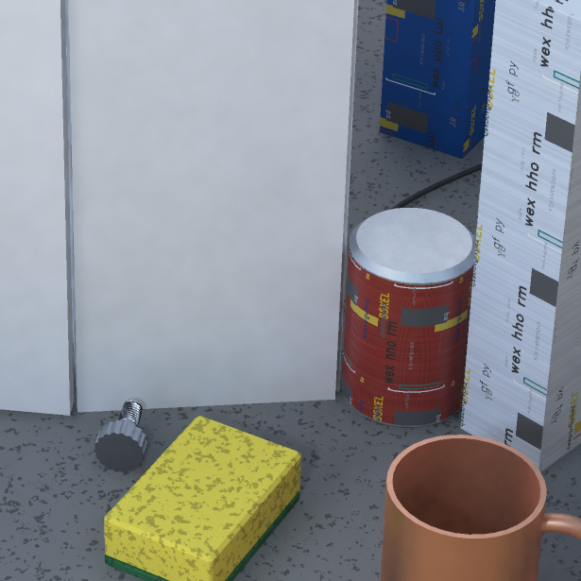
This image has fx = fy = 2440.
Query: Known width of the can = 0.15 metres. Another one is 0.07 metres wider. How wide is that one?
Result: Going by the figure you gave, it's 0.22 metres.
